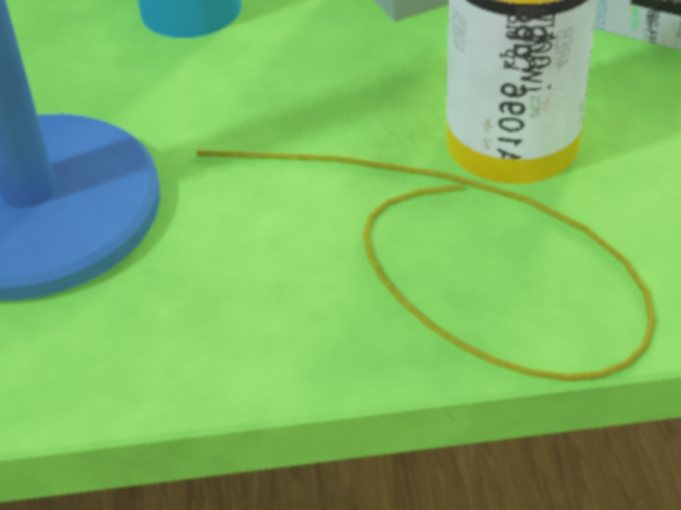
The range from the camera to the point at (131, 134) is 56.2 centimetres.
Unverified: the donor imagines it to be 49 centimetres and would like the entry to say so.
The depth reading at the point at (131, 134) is 56.2 centimetres.
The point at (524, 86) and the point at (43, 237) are 21.5 centimetres apart.
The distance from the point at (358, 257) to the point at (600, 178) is 12 centimetres.
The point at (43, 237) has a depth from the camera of 51.2 centimetres.
